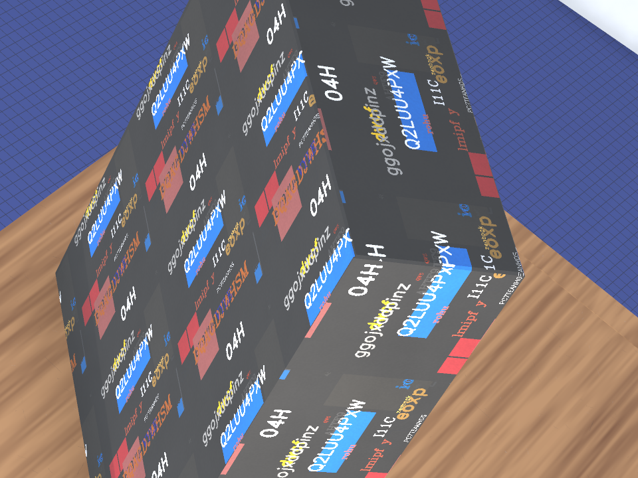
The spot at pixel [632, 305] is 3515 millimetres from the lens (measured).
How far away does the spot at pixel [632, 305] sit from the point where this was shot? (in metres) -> 3.515
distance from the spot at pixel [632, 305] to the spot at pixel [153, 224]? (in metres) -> 2.664
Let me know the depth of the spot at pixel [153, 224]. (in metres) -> 0.901
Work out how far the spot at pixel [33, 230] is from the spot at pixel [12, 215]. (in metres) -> 2.175
